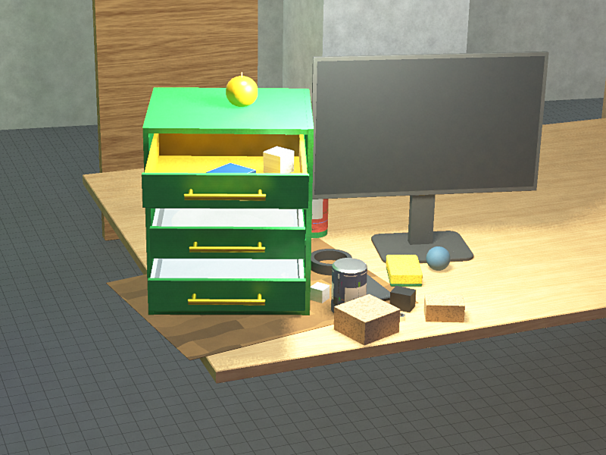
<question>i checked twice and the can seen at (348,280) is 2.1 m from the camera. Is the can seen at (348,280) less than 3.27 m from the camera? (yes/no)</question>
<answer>yes</answer>
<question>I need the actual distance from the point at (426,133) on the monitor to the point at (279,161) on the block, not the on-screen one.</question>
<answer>about 0.42 m</answer>
